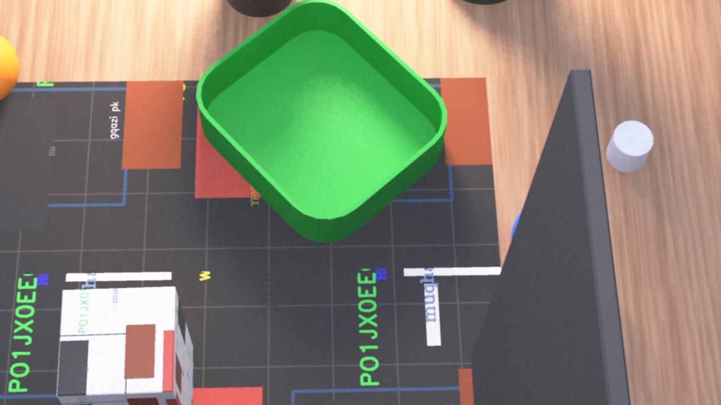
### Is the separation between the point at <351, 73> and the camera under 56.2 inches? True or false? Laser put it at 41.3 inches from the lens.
true

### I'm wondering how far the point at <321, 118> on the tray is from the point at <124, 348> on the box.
around 11.7 inches

